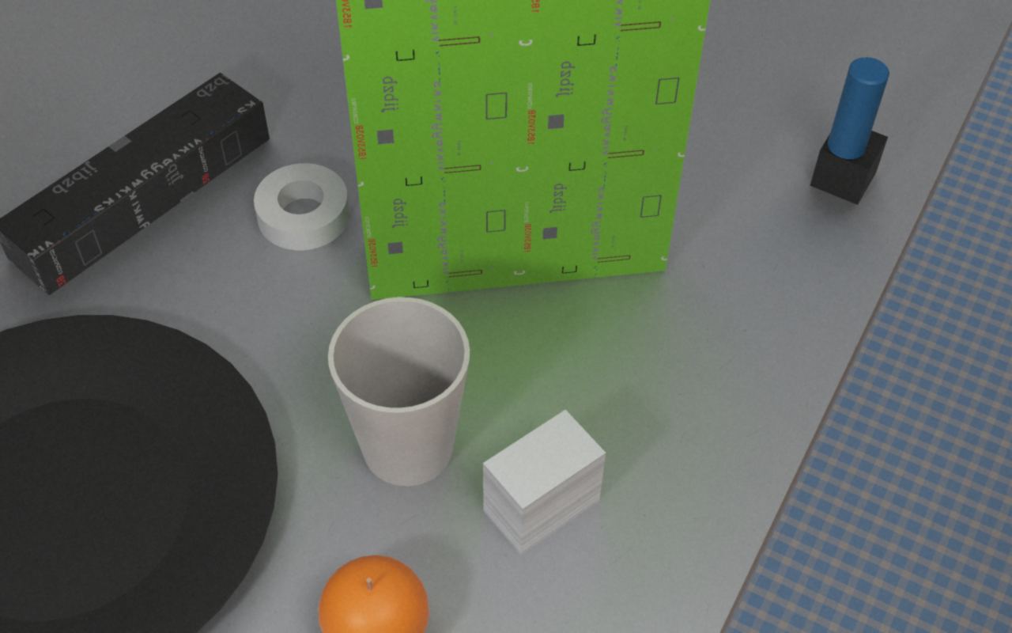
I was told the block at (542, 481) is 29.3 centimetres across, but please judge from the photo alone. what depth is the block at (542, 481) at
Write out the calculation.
True span ≈ 8.0 cm
Opposite edges: (489, 517), (596, 443)
Span in the image = √((596 - 489)² + (517 - 443)²) = 130 px
Focal length ≈ 1320 px
Depth = focal length × true span / span in the image = 1320 × 8.0 / 130 = 81.2 cm
